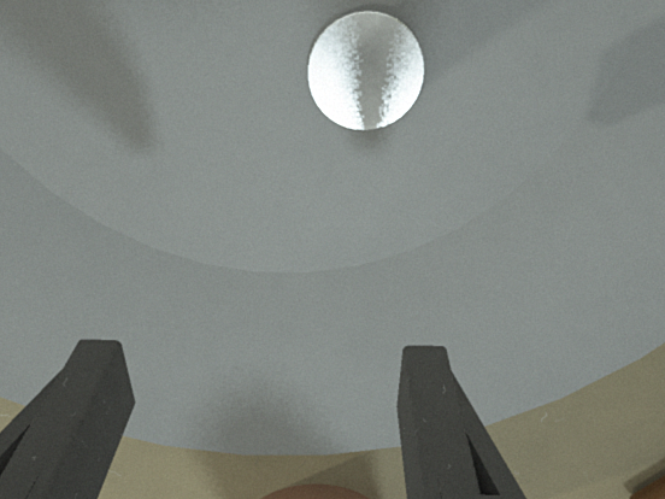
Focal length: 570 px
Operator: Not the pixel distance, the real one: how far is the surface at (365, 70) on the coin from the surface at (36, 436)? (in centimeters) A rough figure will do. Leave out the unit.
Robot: 8
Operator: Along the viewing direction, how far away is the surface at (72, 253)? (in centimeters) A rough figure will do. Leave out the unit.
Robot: 13
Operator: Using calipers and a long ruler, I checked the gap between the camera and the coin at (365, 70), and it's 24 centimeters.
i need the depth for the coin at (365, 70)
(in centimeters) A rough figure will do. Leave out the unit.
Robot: 24
